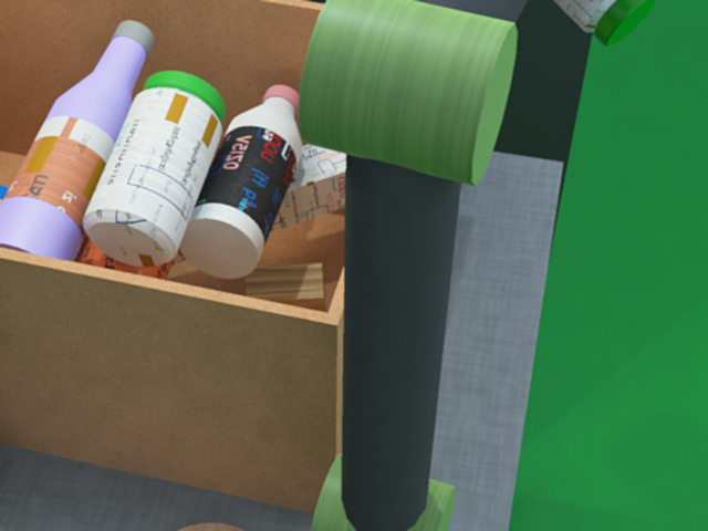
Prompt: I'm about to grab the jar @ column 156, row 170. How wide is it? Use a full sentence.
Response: The physical width of the jar @ column 156, row 170 comes out to 64 mm.

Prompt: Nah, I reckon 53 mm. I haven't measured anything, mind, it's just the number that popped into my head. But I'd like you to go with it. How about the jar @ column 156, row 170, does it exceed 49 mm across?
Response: yes

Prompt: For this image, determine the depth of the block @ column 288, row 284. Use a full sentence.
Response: The distance between the lens and the block @ column 288, row 284 is 1046 mm.

